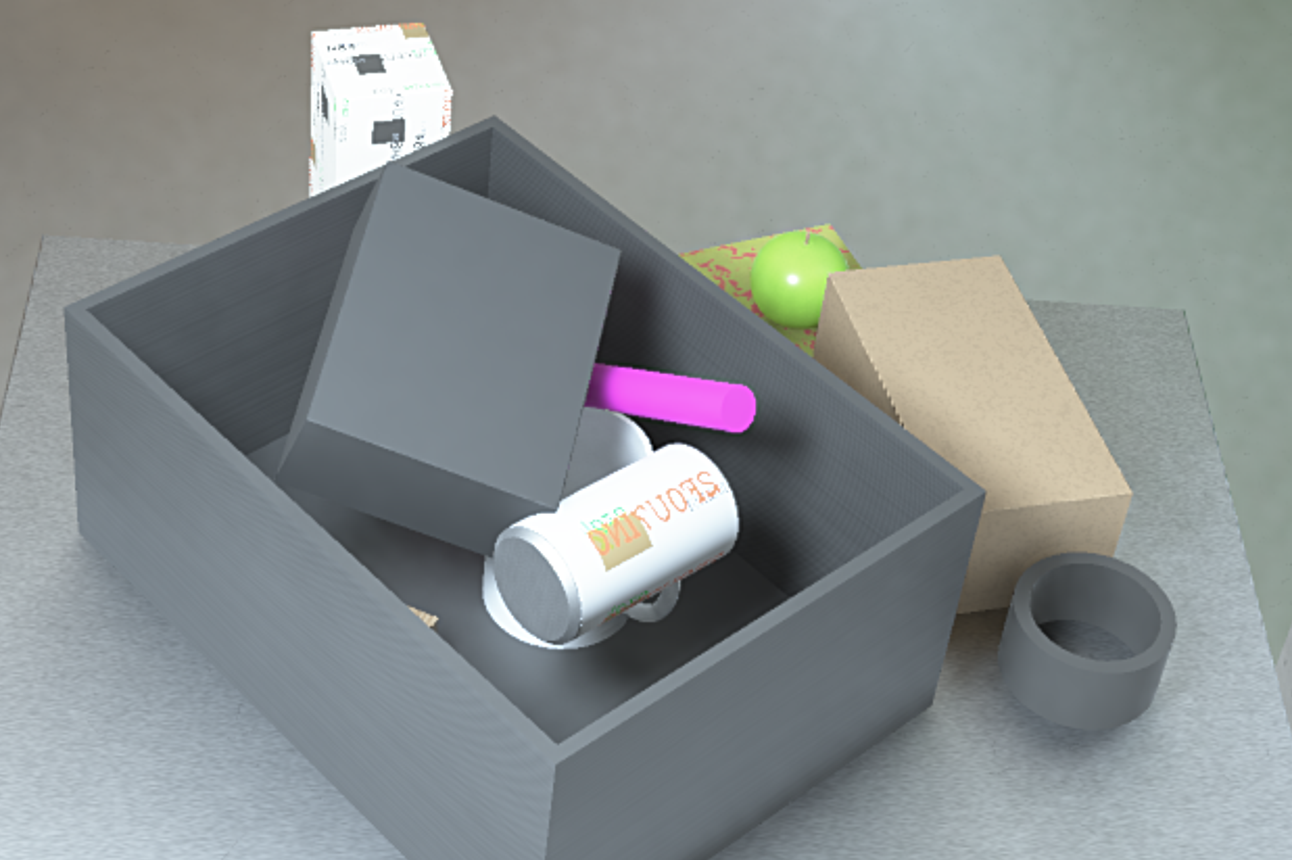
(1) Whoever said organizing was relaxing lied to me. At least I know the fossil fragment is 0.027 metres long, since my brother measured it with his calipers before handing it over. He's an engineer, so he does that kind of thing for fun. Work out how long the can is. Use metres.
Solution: 0.13 metres
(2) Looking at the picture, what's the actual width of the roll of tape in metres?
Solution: 0.09 metres
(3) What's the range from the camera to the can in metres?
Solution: 1.36 metres
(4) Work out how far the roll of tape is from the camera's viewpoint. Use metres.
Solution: 1.49 metres
